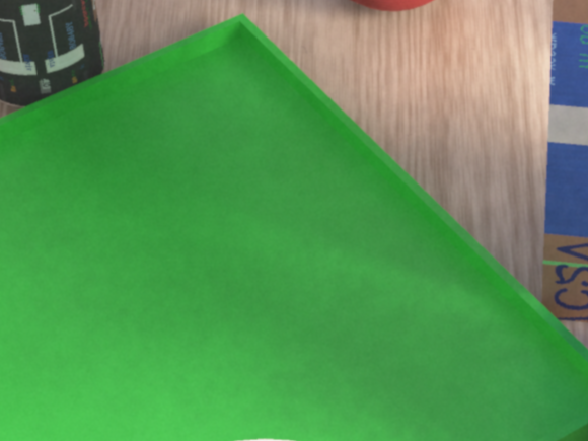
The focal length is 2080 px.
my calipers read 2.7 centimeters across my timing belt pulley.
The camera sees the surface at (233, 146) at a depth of 86.3 centimeters.
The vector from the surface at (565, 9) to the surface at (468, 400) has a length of 15.6 centimeters.
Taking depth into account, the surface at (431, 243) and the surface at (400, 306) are 3.6 centimeters apart.
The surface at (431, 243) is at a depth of 81.5 centimeters.
